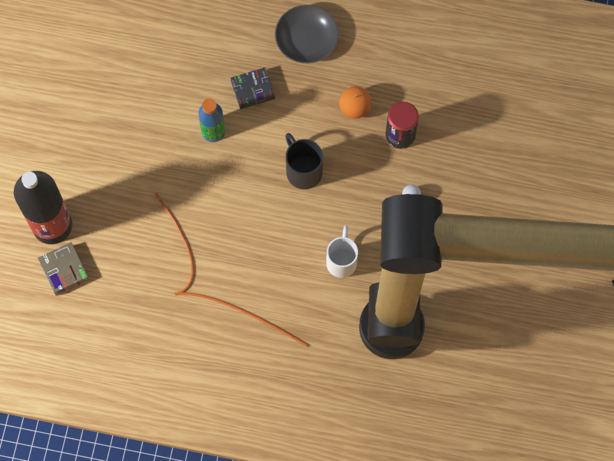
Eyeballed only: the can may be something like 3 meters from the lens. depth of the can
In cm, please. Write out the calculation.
Physical size ≈ 6.3 cm
Endpoints: (387, 123), (417, 127)
Size in pixels = √((417 − 387)² + (127 − 123)²) = 30 px
Focal length ≈ 1700 px
Distance from the camera = focal length × physical size ÷ size in pixels = 1700 × 6.3 ÷ 30 = 357.0 cm
